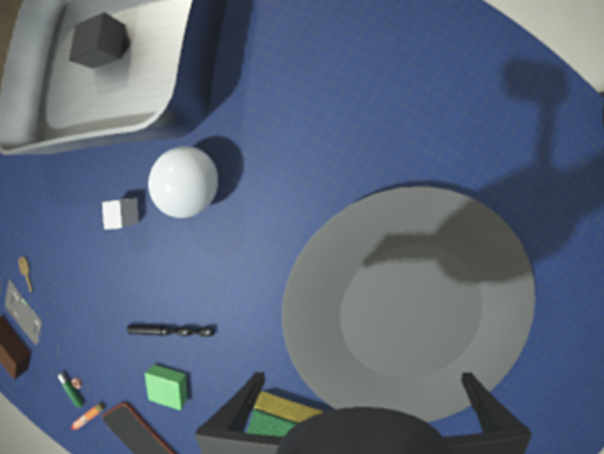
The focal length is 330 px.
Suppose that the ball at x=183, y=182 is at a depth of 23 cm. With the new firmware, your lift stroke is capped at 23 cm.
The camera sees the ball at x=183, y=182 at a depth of 23 cm.
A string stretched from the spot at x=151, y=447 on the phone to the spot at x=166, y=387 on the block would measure 13.7 cm.
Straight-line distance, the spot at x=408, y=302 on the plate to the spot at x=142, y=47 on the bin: 35.2 cm.
